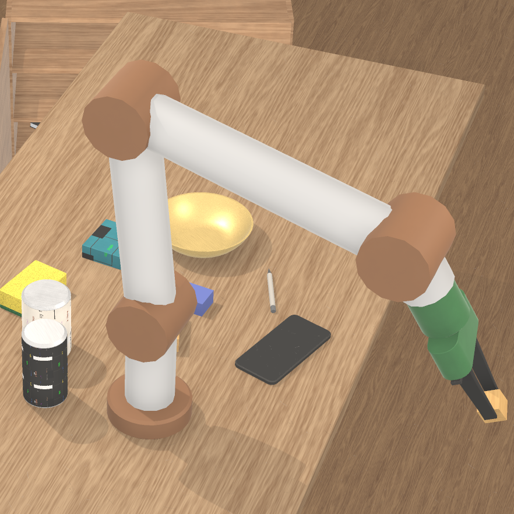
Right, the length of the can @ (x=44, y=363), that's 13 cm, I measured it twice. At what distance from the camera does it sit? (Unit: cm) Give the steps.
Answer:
True size = 13.0 cm (given)
Edge pixels: (44, 319), (44, 407)
Size in pixels = 407 - 319 = 88 px
Focal length: about 1890 px
Distance = focal length * true size / size in pixels = 1890 * 13.0 / 88 = 279.2 cm
